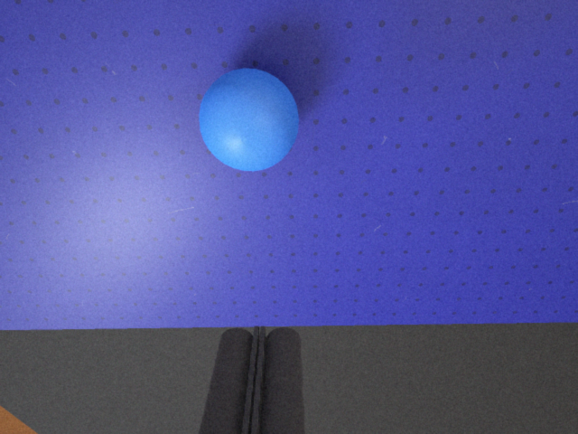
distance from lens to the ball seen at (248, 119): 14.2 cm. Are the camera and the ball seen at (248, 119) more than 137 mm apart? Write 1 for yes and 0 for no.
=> 1
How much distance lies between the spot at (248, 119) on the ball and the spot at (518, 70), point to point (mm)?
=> 135 mm
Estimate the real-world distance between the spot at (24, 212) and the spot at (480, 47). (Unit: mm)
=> 271 mm
